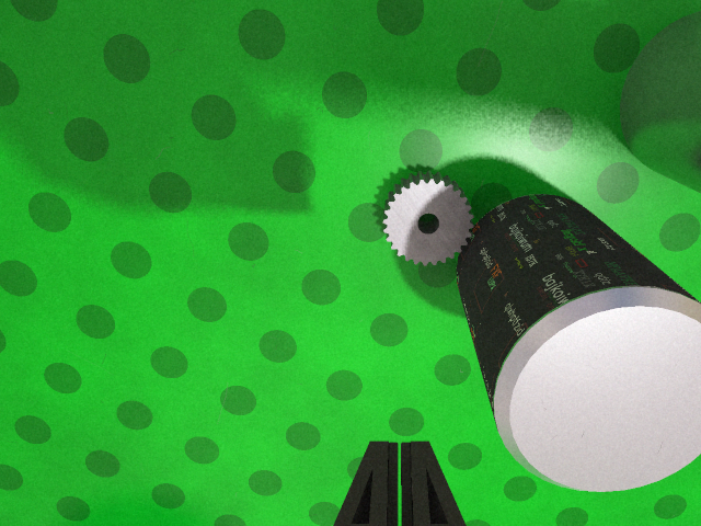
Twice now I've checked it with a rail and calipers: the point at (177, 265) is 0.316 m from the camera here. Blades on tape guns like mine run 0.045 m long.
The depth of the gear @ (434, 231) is 0.276 m.
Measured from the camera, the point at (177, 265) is 0.316 m away.
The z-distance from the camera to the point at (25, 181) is 0.304 m.
